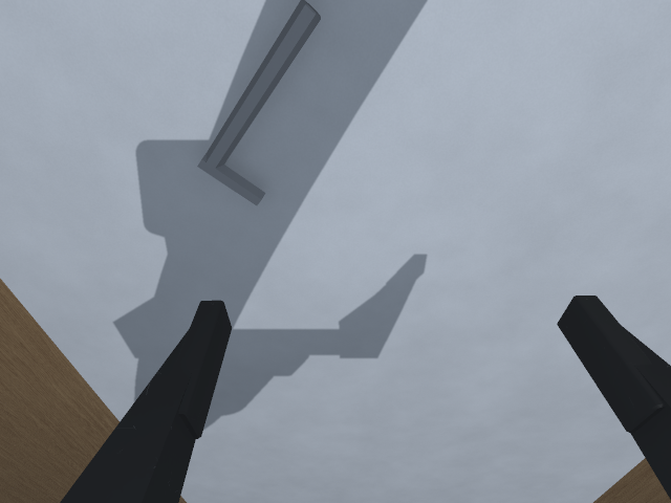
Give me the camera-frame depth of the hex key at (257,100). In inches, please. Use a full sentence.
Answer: The z-distance from the camera to the hex key at (257,100) is 5.4 in.
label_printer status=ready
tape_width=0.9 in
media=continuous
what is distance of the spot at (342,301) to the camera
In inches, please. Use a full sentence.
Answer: The distance from the camera to the spot at (342,301) is 8.5 in.
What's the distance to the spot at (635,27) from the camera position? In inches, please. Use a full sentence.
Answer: The spot at (635,27) has a depth from the camera of 5 in.
